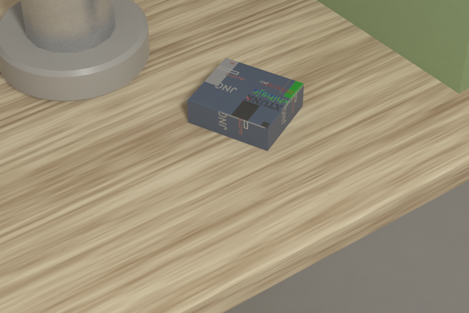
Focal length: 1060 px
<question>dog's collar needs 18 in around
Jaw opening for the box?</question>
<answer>approx. 3.4 in</answer>
